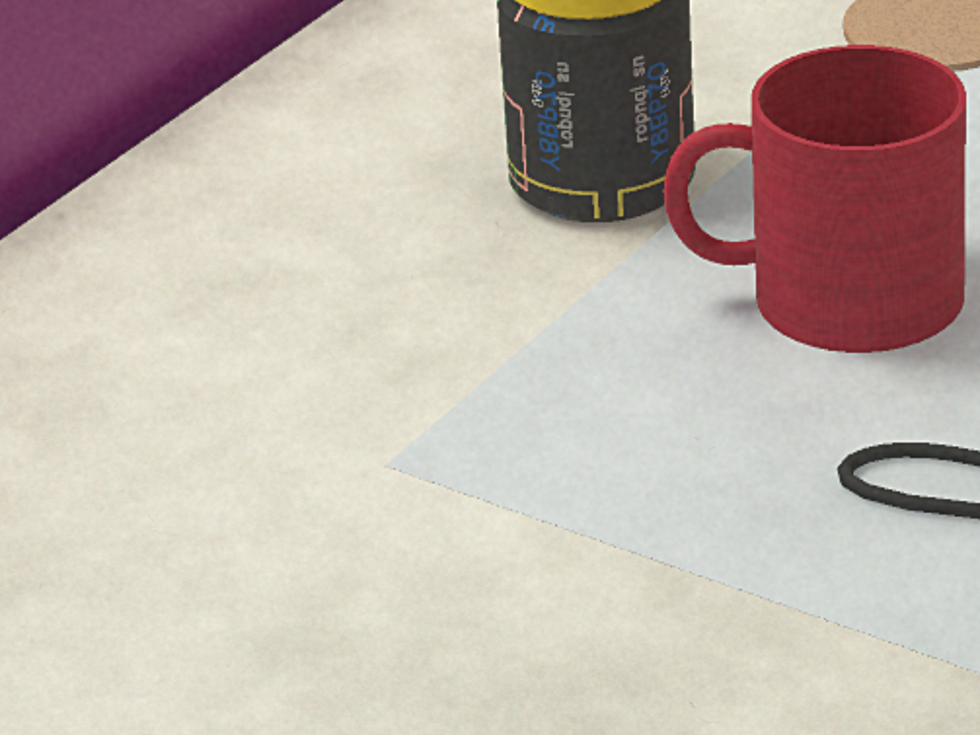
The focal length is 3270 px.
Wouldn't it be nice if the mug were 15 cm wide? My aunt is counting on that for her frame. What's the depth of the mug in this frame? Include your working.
Physical size ≈ 12.3 cm
Edges: (665, 198), (965, 198)
Size in the image = 965 - 665 = 300 px
Distance from the camera = focal length * physical size / size in the image = 3270 * 12.3 / 300 = 134.1 cm
